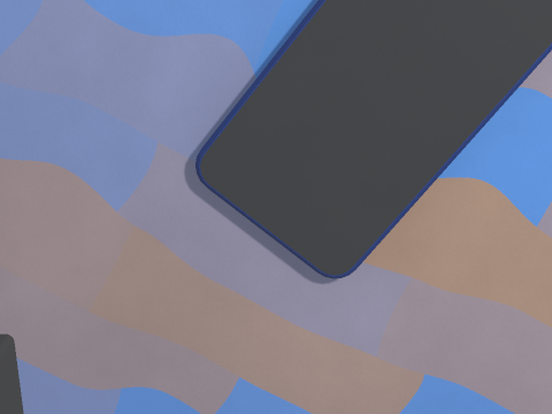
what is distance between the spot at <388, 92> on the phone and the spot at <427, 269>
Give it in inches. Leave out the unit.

2.8

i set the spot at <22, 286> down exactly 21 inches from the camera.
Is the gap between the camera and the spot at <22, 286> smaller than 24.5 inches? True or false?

True

